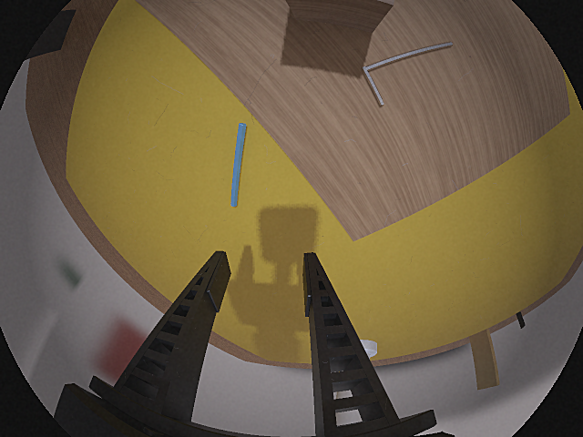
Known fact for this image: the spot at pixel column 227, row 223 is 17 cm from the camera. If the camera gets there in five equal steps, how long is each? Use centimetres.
3.4
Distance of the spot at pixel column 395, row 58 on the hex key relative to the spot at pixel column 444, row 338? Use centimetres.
50.2
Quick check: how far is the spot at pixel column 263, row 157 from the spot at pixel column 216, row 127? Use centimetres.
4.1
